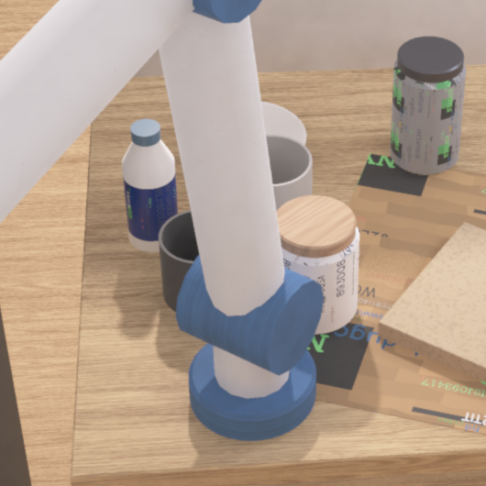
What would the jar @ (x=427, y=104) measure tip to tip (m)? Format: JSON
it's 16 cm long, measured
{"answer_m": 0.16}
